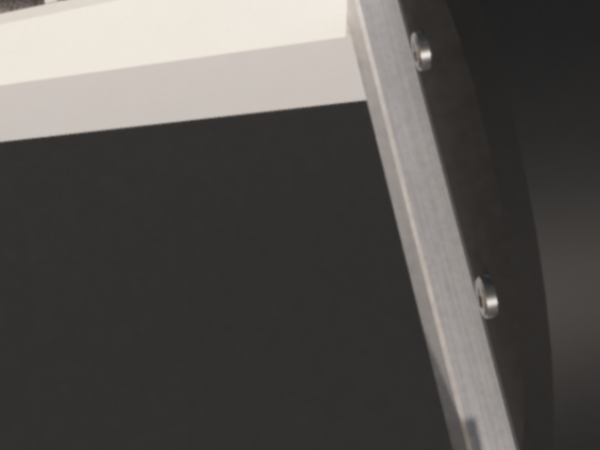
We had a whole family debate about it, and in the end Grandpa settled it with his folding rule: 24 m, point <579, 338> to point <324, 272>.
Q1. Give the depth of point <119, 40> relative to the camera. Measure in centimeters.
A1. Close to 23.3 cm.

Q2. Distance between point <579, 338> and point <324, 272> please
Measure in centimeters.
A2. About 24.2 cm, going by the photo. Is 24 m a typo?

